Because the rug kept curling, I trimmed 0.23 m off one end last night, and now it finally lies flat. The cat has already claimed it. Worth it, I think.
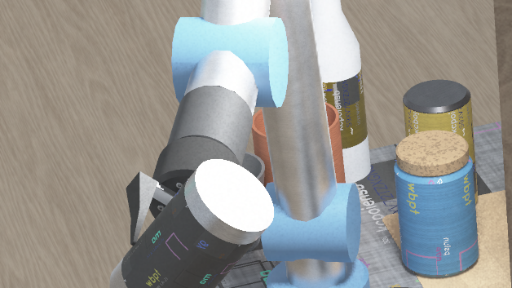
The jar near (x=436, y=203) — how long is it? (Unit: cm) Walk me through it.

Depth ≈ 246.8 cm
Edges: (430, 130), (441, 277)
Apparent size = √((441 − 430)² + (277 − 130)²) = 147 px
Focal length ≈ 2630 px
Actual size = depth × apparent size / focal length = 246.8 × 147 / 2630 = 13.8 cm
